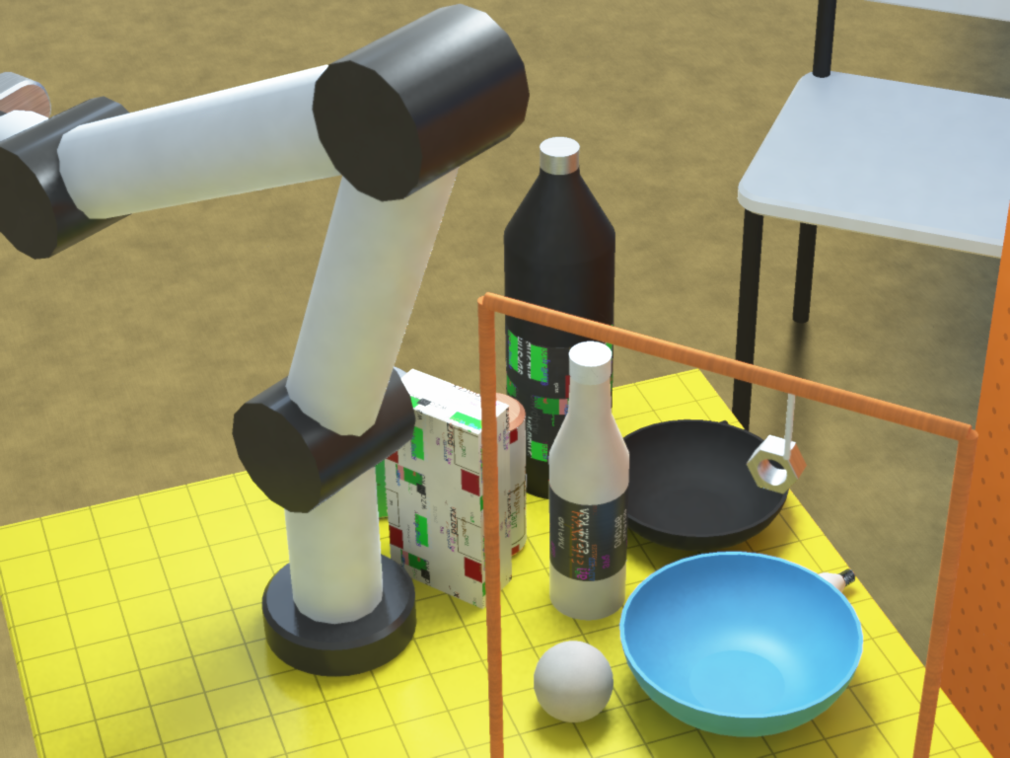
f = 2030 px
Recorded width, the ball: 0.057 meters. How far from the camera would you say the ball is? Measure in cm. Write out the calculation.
True size = 5.7 cm, as given
Edges: (534, 682), (613, 682)
Size in the image = 613 - 534 = 79 px
Distance = focal length * true size / size in the image = 2030 * 5.7 / 79 = 146.5 cm
